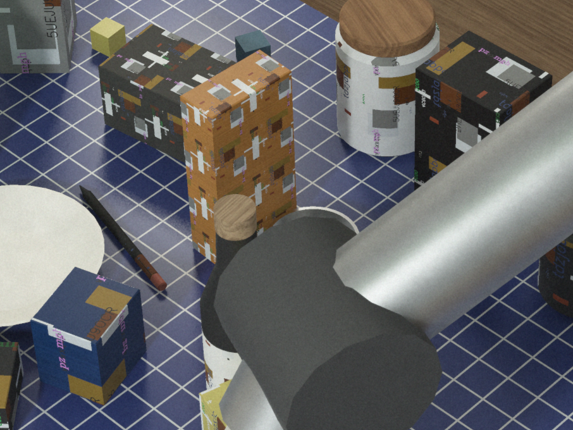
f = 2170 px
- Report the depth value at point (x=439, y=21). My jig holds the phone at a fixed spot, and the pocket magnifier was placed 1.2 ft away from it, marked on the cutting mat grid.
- ~10.4 ft.
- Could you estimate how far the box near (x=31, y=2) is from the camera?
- ~6.4 ft.
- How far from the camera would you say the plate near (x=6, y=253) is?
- ~6 ft.
